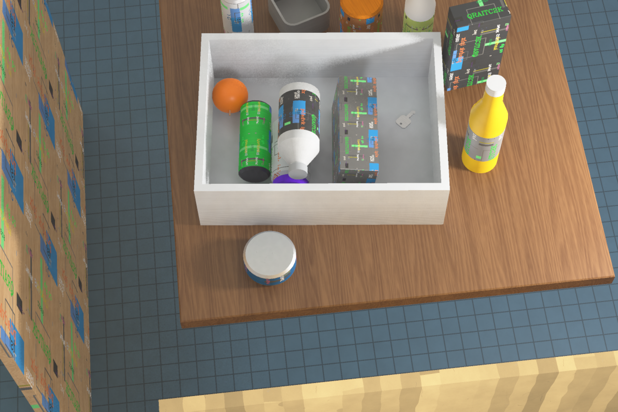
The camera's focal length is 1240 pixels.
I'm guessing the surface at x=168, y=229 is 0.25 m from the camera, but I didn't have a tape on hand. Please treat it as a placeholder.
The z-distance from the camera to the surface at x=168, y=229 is 3 m.
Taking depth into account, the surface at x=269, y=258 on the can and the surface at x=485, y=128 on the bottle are 0.4 m apart.
